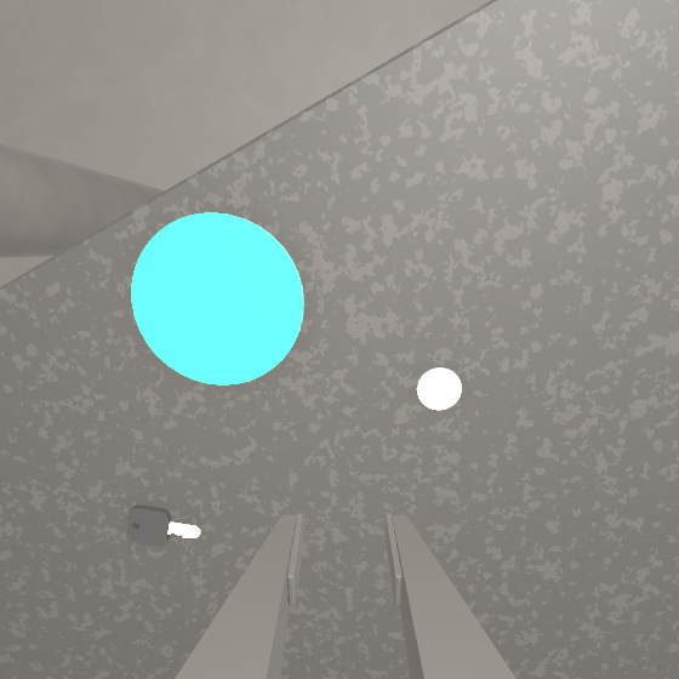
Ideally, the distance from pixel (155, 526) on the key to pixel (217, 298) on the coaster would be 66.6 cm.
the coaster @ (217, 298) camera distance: 20.5 cm
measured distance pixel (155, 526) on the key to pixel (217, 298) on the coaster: 14.1 cm
